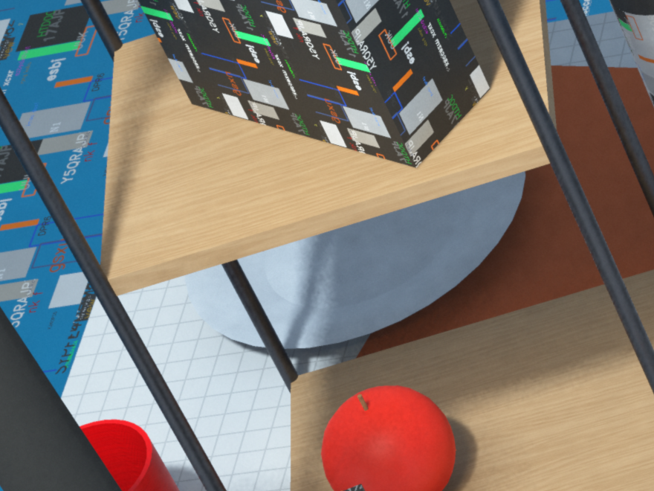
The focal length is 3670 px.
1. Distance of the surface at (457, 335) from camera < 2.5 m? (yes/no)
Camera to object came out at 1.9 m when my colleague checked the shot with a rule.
Yes.
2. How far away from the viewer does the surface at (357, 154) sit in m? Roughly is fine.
1.6 m.
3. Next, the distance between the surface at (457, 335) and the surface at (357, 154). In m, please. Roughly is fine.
0.3 m.
